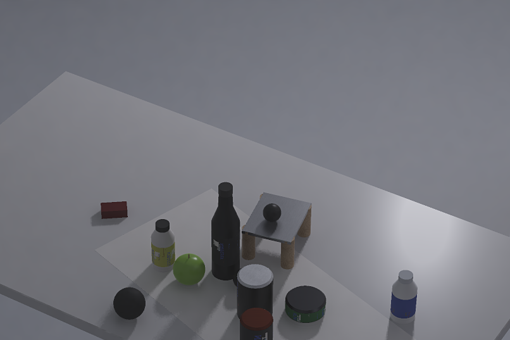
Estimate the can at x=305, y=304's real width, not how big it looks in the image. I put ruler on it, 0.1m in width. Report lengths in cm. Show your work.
Physical size = 10.0 cm (your figure)
So the width is 10.0 cm.
